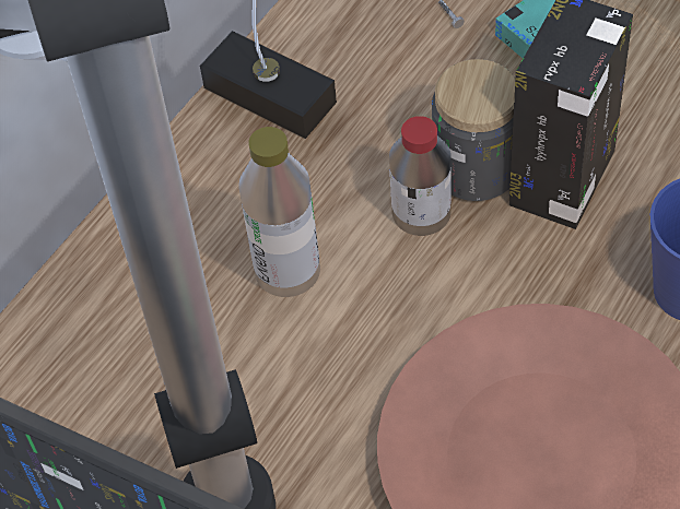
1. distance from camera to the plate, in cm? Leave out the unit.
130
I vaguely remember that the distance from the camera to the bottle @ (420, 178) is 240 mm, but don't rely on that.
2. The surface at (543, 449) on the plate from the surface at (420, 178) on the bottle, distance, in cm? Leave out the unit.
25
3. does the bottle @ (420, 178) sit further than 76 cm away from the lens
Yes.
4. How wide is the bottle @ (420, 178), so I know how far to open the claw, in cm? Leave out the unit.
5
